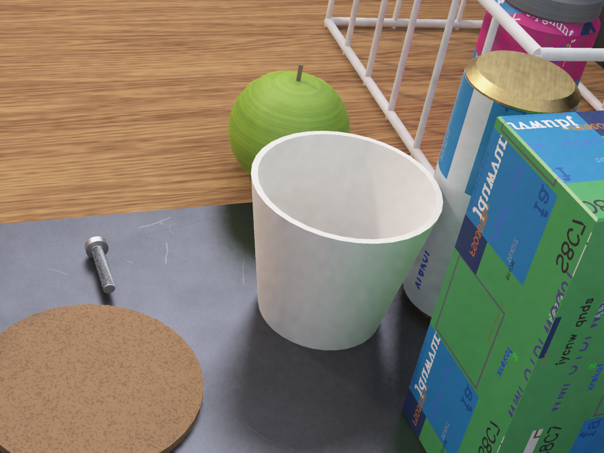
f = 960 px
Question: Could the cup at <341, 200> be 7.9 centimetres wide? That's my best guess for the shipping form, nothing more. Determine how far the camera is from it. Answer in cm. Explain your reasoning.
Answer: Real size ≈ 8.0 cm
Opposite edges: (252, 194), (404, 278)
Apparent size = √((404 − 252)² + (278 − 194)²) = 174 px
Distance from the camera = focal length × real size / apparent size = 960 × 8.0 / 174 = 44.1 cm
